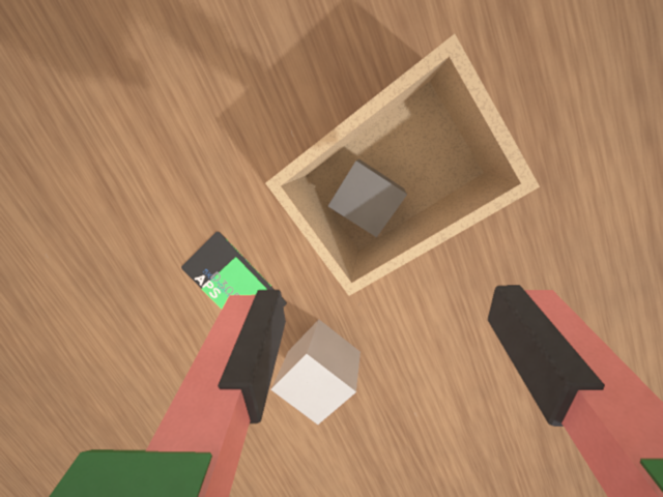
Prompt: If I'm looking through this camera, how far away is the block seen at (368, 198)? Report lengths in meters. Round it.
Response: 0.2 m or so.

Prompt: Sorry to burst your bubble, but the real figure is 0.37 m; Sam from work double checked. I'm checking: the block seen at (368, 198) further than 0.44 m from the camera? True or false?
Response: False

